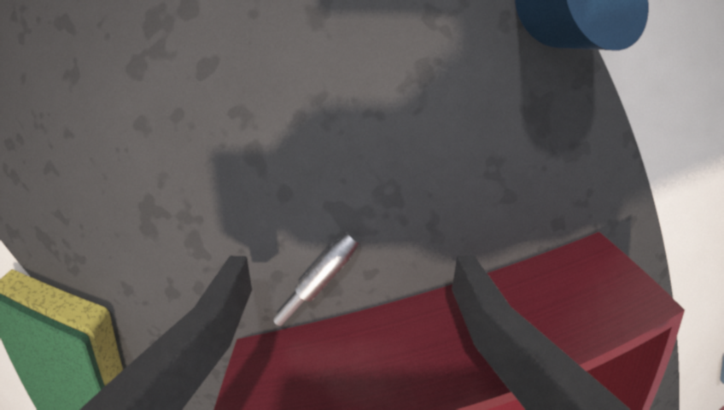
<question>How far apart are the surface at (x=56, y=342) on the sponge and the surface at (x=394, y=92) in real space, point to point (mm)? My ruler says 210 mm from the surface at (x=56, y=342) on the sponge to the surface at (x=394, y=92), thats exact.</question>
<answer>I'll go with the given 210mm.</answer>
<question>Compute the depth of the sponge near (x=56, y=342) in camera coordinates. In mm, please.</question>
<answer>140mm.</answer>
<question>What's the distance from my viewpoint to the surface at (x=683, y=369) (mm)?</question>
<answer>That's 225mm.</answer>
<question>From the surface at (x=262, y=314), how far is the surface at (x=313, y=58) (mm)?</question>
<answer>Straight line: 119mm.</answer>
